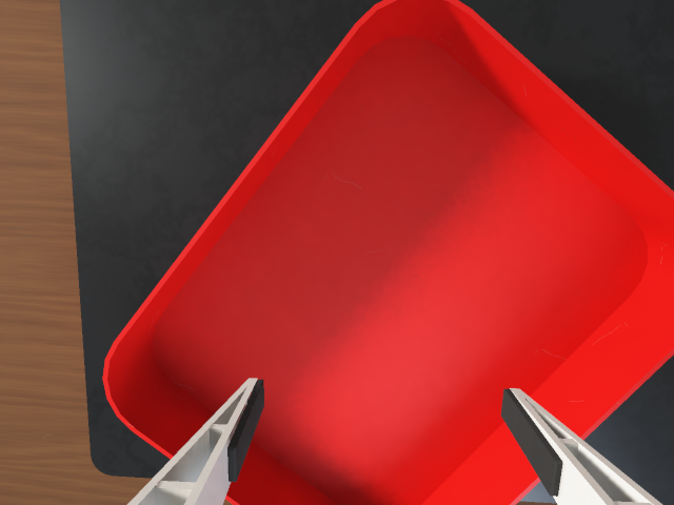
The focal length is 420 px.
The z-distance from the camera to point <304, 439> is 10 inches.
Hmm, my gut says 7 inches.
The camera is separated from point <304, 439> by 10 inches.
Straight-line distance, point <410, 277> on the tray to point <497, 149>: 3 inches.
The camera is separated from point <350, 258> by 9 inches.
